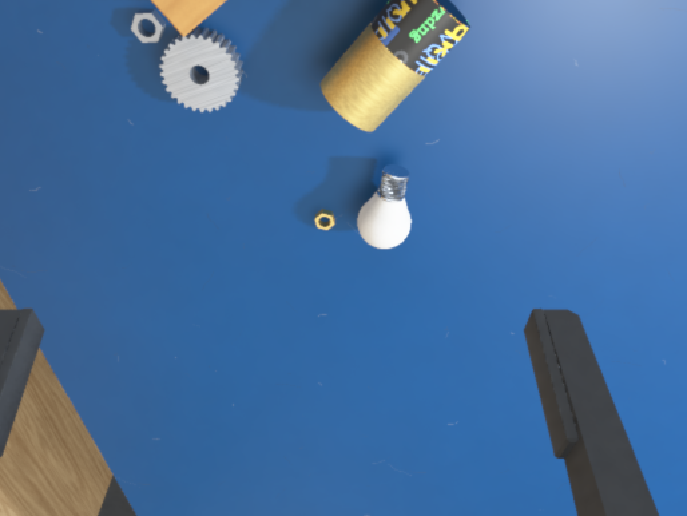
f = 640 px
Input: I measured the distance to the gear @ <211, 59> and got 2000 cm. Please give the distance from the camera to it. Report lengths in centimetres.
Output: Roughly 28.5 cm. The 2000 cm figure must have the wrong number or unit.
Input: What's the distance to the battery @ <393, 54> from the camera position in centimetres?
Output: 26 cm
